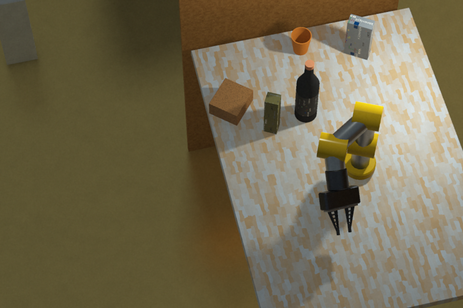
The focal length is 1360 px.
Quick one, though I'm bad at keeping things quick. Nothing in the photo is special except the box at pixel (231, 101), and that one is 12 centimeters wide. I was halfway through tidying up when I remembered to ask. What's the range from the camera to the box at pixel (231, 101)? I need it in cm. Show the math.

True span ≈ 12.0 cm (from the question)
Opposite edges: (215, 93), (246, 109)
Span in pixels = √((246 − 215)² + (109 − 93)²) = 35 px
Depth = focal length × true span / span in pixels = 1360 × 12.0 / 35 = 466.3 cm
